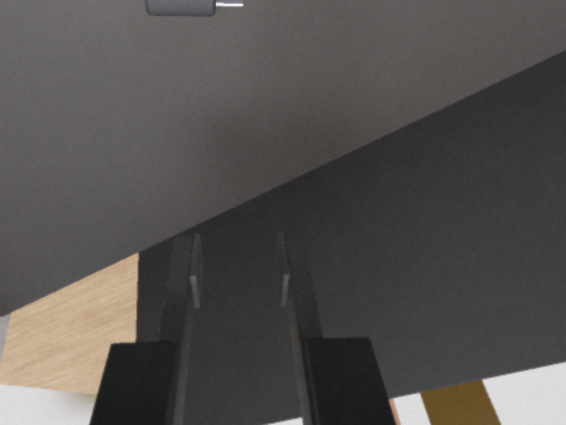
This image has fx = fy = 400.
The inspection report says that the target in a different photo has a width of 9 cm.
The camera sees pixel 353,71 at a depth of 32 cm.
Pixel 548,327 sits 52 cm from the camera.
